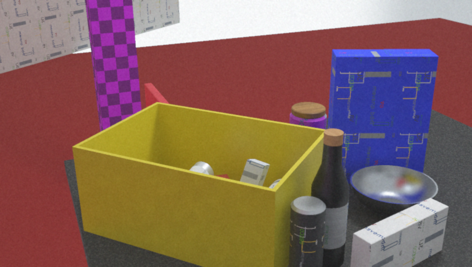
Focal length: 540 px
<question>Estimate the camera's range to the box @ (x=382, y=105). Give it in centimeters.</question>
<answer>108.6 cm, roughly.</answer>
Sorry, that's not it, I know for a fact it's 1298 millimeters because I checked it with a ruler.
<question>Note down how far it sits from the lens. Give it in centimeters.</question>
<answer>Depth: 129.8 cm.</answer>
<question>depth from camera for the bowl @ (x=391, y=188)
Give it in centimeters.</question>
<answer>Depth: 132.2 cm.</answer>
